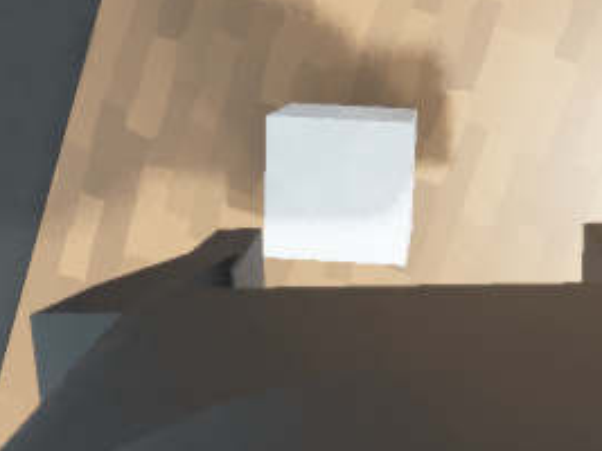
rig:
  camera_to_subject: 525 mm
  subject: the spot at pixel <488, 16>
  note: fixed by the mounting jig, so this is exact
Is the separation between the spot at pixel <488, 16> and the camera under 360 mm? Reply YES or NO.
NO
